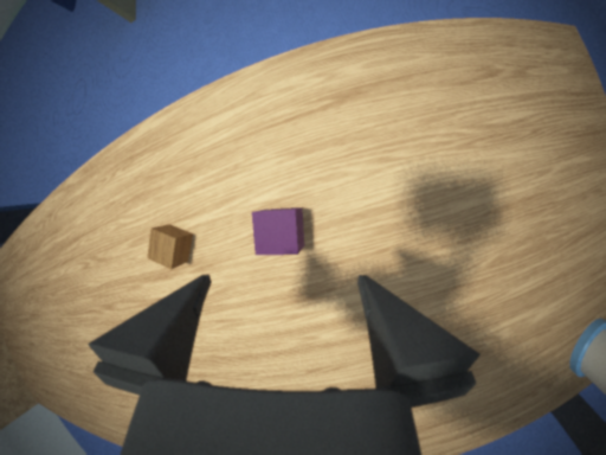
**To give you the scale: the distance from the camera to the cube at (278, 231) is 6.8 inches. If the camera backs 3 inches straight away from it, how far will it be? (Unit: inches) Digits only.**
9.8

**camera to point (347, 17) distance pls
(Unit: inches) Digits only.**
28.8

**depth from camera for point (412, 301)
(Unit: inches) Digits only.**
7.6

